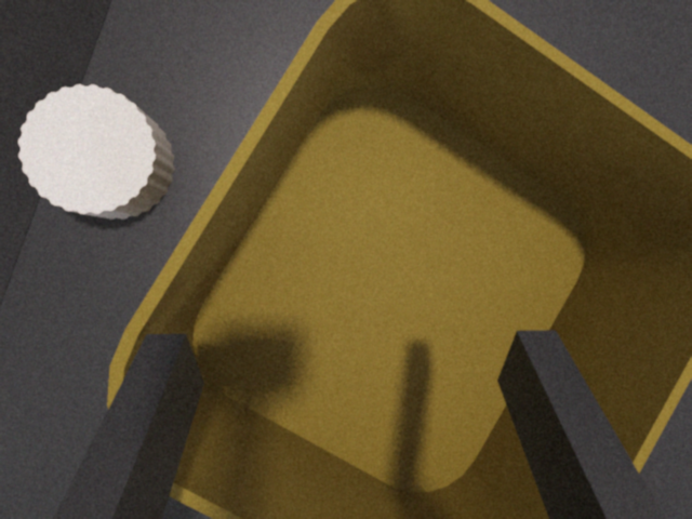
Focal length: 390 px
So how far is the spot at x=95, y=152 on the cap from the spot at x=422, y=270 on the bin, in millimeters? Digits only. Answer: 164
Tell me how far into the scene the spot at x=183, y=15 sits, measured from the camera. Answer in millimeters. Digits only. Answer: 200
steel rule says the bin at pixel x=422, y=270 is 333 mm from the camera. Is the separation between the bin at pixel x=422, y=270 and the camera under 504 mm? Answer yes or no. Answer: Yes.
